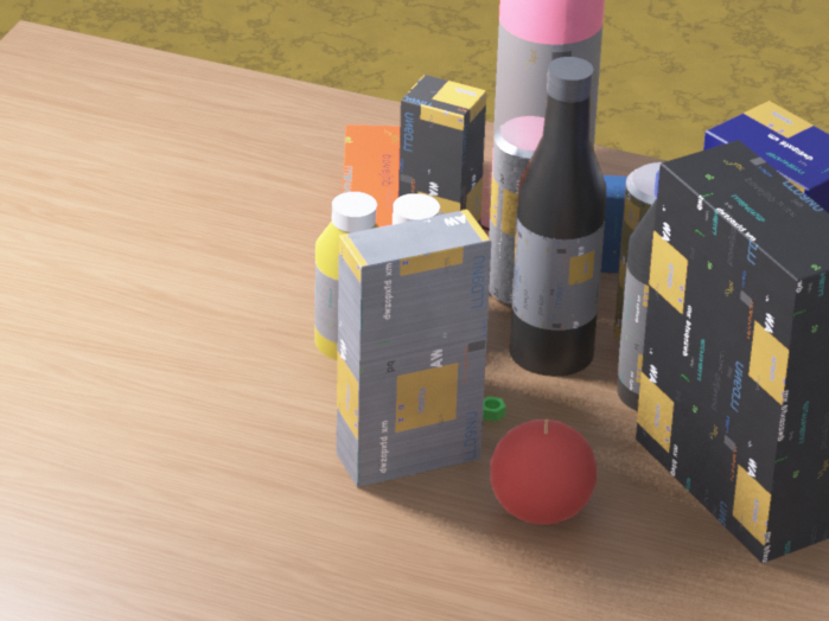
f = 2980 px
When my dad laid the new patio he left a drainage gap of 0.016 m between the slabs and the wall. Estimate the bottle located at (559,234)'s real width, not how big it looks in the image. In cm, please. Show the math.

Distance ≈ 201.5 cm
Edges: (518, 214), (604, 219)
Size in pixels = √((604 − 518)² + (219 − 214)²) = 86 px
Real size = distance × size in pixels / focal length = 201.5 × 86 / 2980 = 5.8 cm
